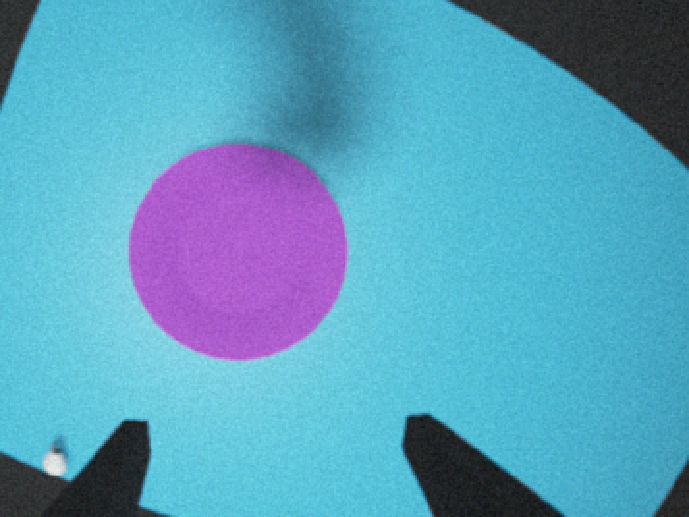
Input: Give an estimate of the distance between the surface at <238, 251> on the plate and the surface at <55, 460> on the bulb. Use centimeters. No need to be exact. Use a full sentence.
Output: The vector from the surface at <238, 251> on the plate to the surface at <55, 460> on the bulb has a length of 29 cm.
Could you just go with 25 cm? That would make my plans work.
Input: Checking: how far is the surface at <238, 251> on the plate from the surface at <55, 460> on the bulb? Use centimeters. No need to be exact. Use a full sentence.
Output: Measured in 3D, the distance from the surface at <238, 251> on the plate to the surface at <55, 460> on the bulb is 29 cm.
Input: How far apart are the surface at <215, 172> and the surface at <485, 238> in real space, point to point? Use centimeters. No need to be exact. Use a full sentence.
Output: Measured in 3D, the distance from the surface at <215, 172> to the surface at <485, 238> is 26 cm.
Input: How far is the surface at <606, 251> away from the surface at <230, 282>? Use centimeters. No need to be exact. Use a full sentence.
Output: A string stretched from the surface at <606, 251> to the surface at <230, 282> would measure 42 cm.
